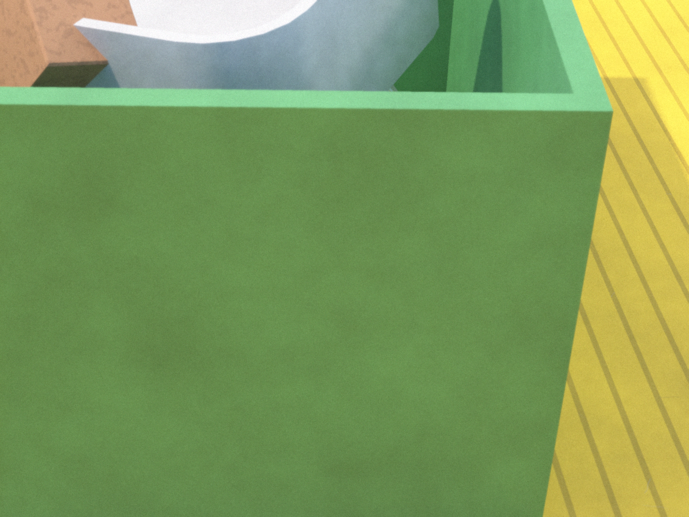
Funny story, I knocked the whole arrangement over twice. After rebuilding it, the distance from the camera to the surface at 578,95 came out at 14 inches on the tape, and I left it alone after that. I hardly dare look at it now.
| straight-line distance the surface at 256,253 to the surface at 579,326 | 8 inches |
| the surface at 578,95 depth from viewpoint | 14 inches |
